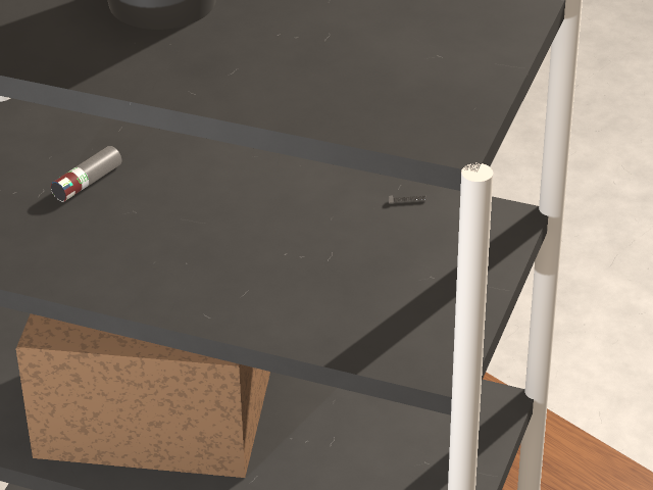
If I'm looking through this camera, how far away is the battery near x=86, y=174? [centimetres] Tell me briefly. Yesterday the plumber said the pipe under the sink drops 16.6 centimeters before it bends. It's 116.4 centimeters away.
